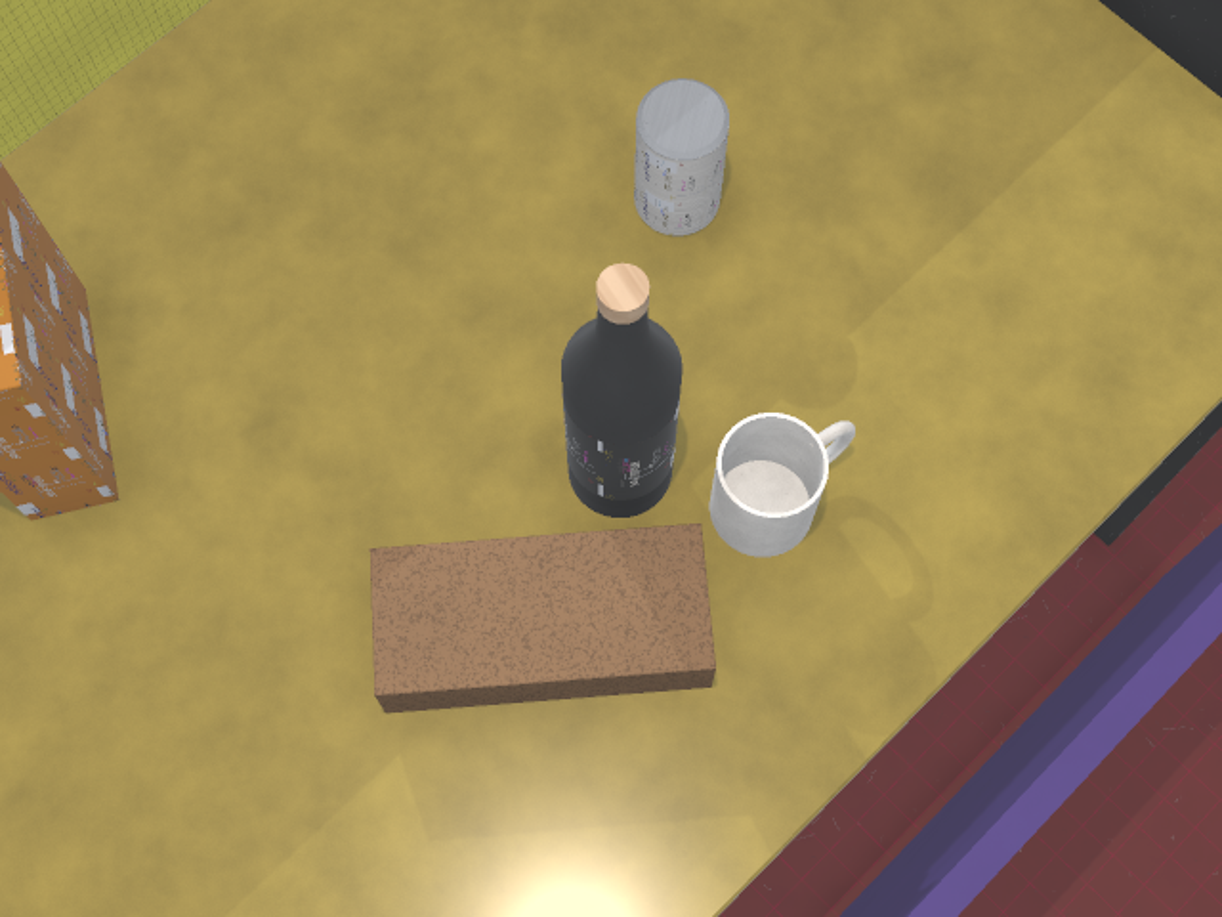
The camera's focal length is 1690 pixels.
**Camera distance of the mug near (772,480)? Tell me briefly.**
Its depth is about 48.1 inches.

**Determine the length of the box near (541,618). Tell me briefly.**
That's around 8.8 inches.

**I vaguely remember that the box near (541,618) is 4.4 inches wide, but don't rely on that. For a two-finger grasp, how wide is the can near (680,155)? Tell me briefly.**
Close to 2.5 inches.

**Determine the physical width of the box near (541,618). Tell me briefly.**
Close to 4.3 inches.

